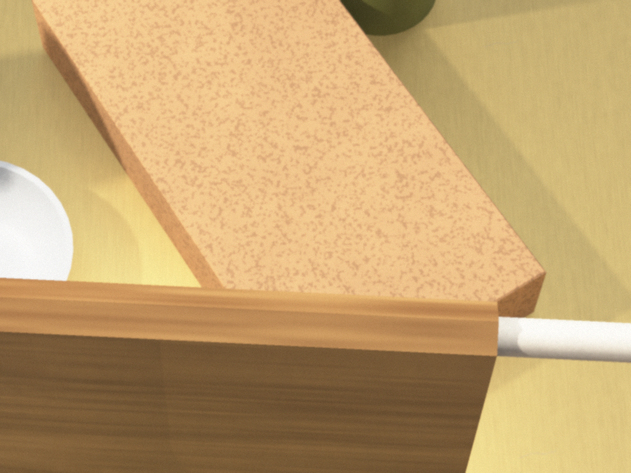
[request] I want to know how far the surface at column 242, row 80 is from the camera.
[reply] About 781 mm
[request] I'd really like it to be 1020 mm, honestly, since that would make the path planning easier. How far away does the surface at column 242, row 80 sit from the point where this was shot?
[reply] About 781 mm
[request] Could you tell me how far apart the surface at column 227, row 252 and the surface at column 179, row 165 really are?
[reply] About 49 mm
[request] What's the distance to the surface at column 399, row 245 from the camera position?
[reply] About 745 mm
